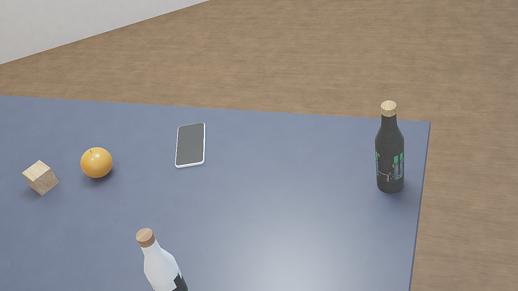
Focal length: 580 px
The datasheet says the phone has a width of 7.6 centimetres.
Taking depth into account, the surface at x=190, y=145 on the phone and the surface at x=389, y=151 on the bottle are 53.9 centimetres apart.
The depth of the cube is 145 centimetres.
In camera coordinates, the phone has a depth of 150.2 centimetres.
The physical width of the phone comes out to 7.6 centimetres.
